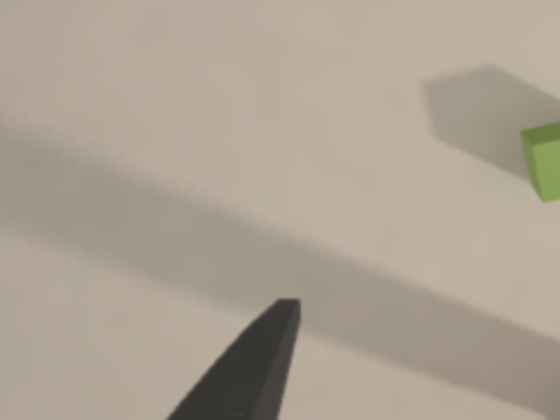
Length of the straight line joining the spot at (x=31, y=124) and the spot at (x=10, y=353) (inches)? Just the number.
7.7
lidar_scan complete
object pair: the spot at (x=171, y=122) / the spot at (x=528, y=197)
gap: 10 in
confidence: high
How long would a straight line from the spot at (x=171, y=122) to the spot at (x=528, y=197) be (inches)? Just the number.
10
